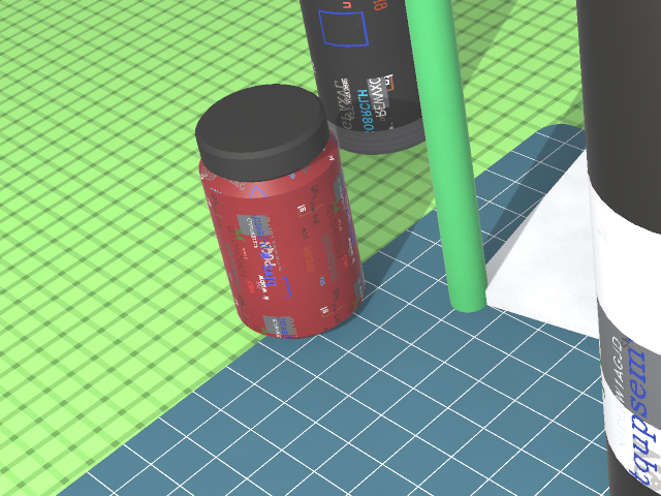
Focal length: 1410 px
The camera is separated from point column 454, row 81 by 567 millimeters.
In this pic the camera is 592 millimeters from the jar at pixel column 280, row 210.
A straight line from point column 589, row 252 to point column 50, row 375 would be 255 millimeters long.
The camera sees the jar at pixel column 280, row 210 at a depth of 592 millimeters.
